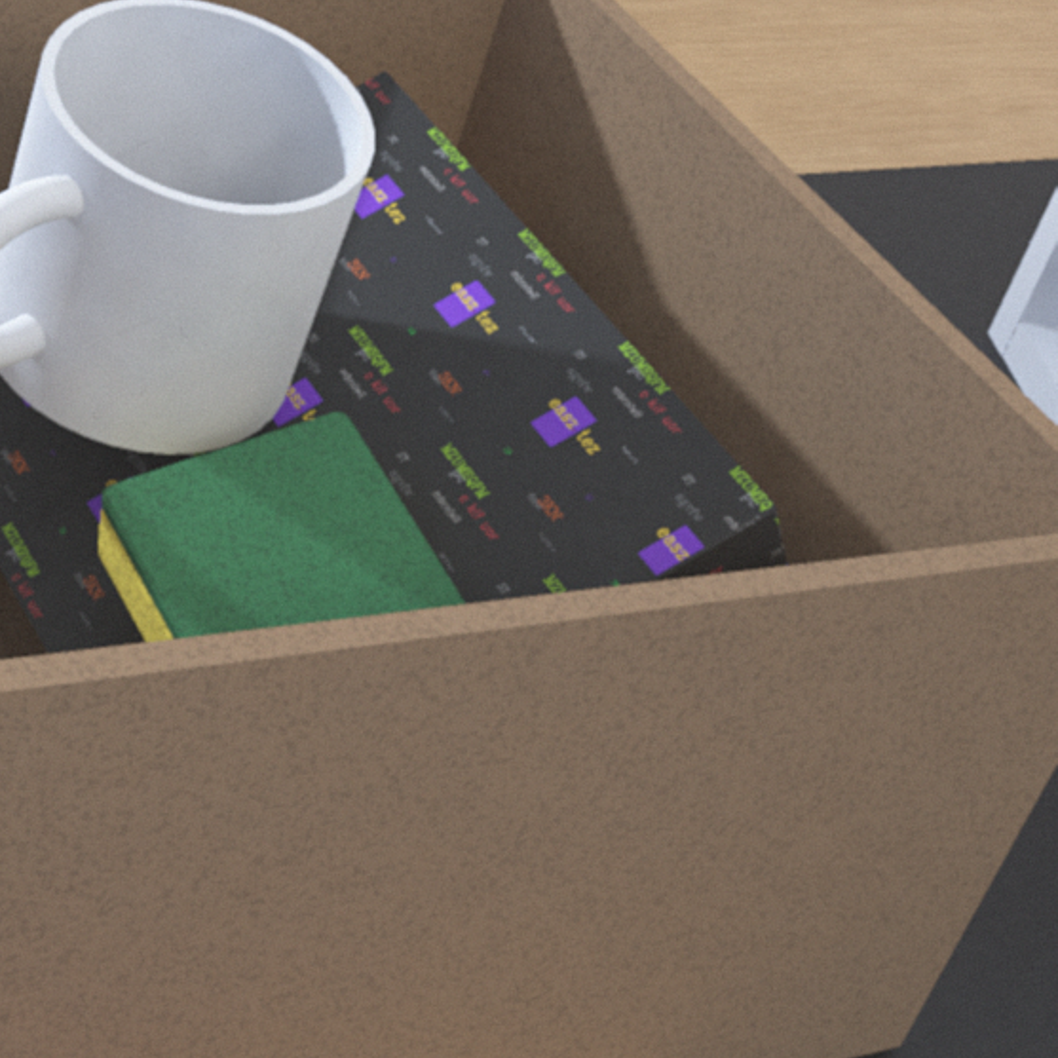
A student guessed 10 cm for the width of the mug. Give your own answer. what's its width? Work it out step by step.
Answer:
Distance ≈ 62.8 cm
Endpoints: (19, 149), (317, 301)
Span in pixels = √((317 − 19)² + (301 − 149)²) = 335 px
Focal length ≈ 2660 px
Real span = distance × span in pixels ÷ focal length = 62.8 × 335 ÷ 2660 = 7.9 cm
